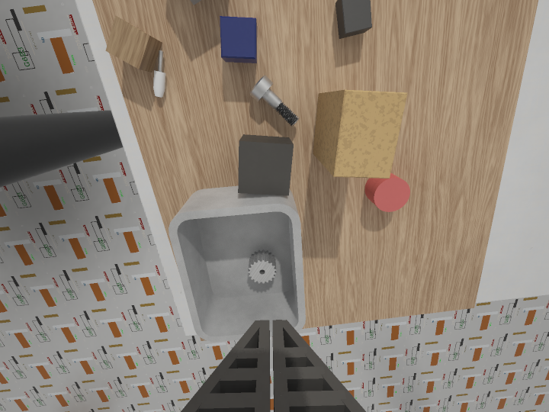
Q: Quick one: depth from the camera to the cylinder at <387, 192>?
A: 277 millimetres
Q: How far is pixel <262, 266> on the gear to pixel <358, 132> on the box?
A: 190 millimetres
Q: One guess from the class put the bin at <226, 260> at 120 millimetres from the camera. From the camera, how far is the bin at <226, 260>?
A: 332 millimetres
